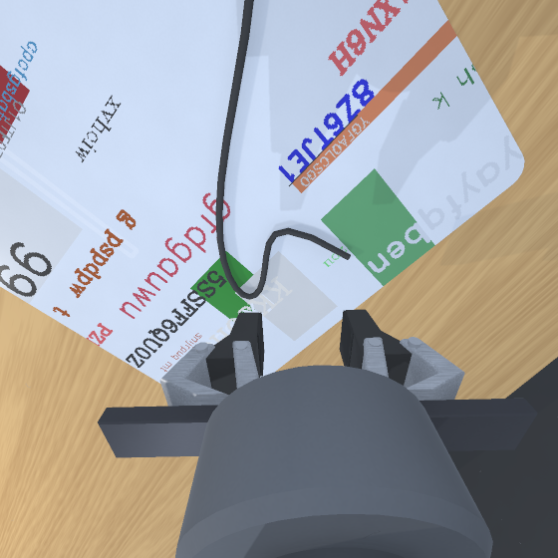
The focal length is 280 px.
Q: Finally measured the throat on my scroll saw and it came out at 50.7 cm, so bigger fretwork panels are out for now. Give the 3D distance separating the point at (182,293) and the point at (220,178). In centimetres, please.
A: 7.6 centimeters
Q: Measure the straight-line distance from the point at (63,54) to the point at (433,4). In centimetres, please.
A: 16.4 centimeters
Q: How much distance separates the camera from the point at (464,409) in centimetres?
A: 8.4 centimeters
